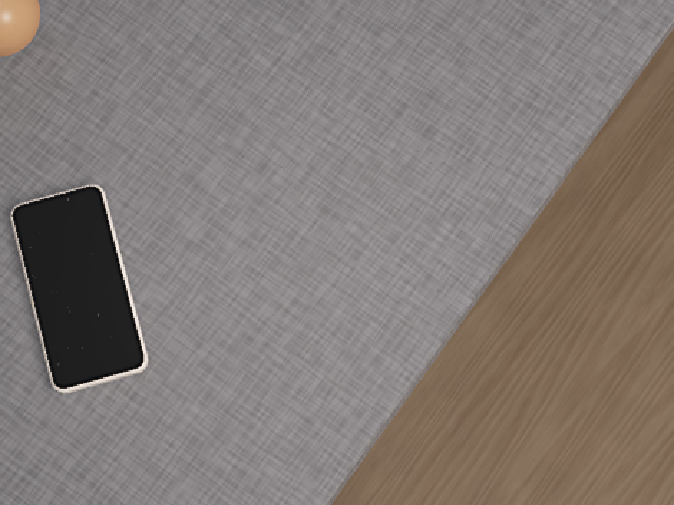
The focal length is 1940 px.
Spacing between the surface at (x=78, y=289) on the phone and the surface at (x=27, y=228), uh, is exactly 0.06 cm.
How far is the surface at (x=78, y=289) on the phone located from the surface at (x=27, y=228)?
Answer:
Roughly 0.06 meters. The 0.06 cm figure must have the wrong number or unit.
